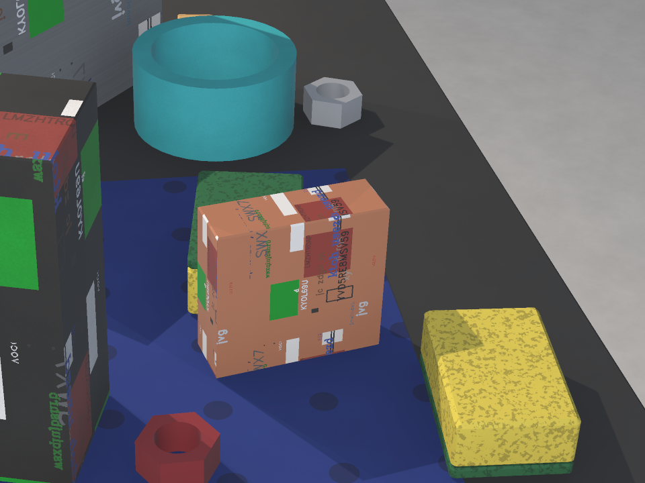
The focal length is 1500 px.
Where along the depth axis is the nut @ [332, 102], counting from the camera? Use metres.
0.91 m.
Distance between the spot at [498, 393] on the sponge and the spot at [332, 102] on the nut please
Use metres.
0.301 m.
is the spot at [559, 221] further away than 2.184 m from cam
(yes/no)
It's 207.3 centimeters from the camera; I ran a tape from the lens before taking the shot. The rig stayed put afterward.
No.
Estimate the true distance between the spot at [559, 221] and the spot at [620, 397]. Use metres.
1.442 m.
